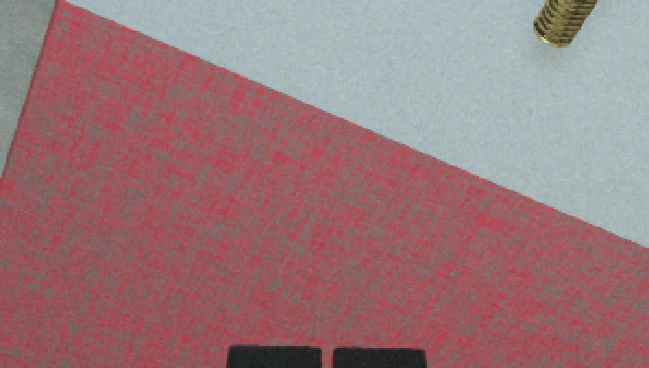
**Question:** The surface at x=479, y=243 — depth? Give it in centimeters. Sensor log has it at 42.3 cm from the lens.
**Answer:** 42.3 cm.

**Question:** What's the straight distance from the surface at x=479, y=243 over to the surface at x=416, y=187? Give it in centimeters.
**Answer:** 3.2 cm.

